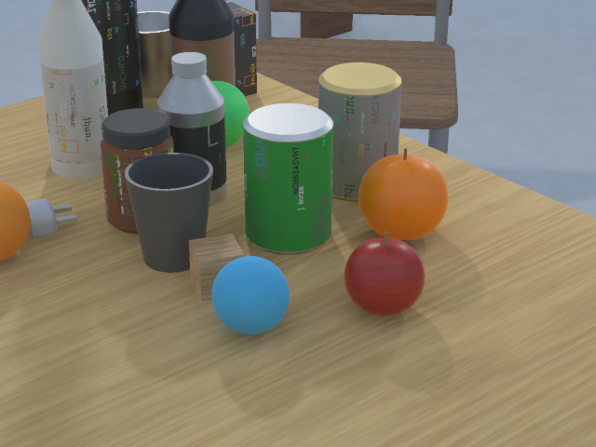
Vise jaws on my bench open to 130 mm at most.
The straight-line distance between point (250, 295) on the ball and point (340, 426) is 121 mm.
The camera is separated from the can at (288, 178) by 973 mm.
